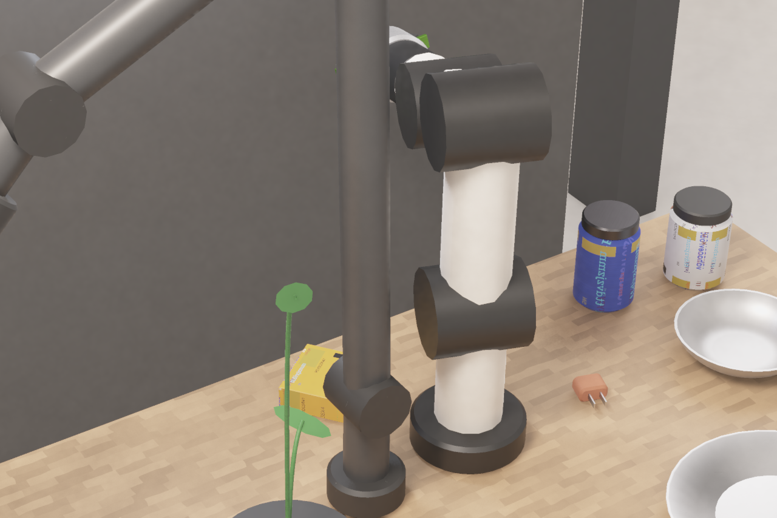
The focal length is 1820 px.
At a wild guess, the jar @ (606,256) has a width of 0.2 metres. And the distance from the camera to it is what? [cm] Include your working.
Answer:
Physical size ≈ 6.8 cm
Edge pixels: (576, 253), (637, 259)
Apparent size = √((637 − 576)² + (259 − 253)²) = 61 px
Distance from the camera = focal length × physical size ÷ apparent size = 1820 × 6.8 ÷ 61 = 202.9 cm
